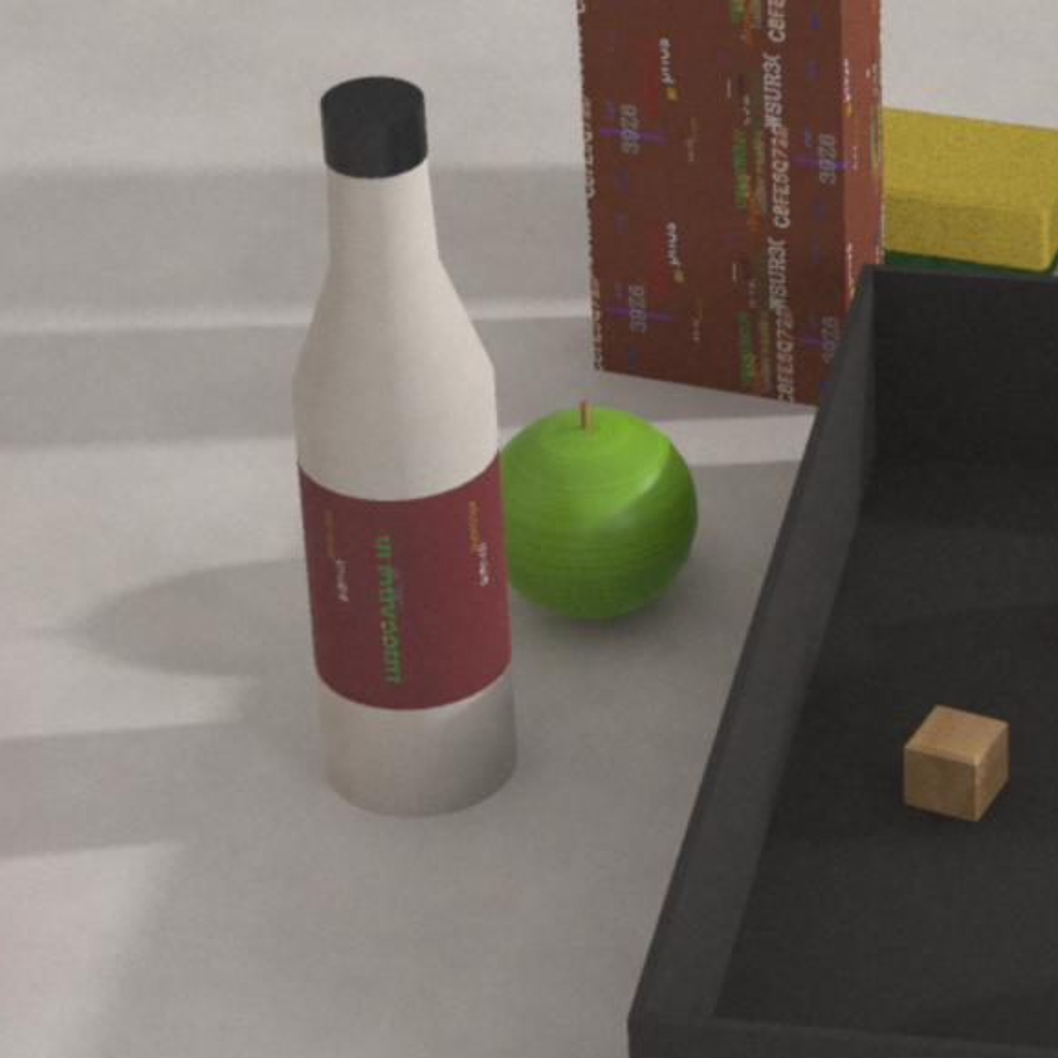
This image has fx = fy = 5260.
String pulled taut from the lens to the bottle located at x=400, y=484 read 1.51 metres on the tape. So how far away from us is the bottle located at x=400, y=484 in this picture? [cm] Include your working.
Depth = 151.0 cm (your figure)
No estimate is needed, so the answer is 151.0 cm.
